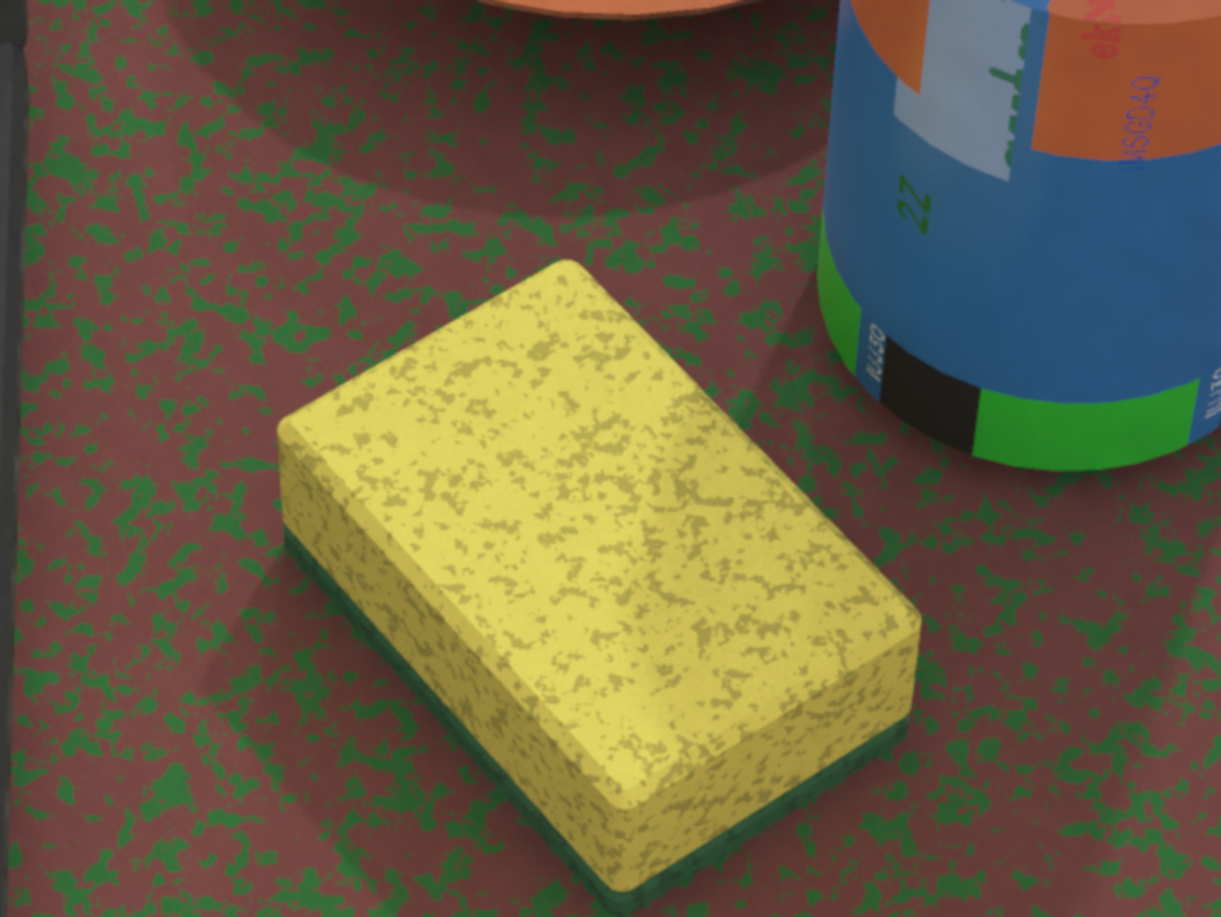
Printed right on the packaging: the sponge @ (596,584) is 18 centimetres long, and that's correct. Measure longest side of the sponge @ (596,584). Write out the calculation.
Physical size: about 18.0 cm (your figure)
There's nothing to calculate: the length is 18.0 cm.
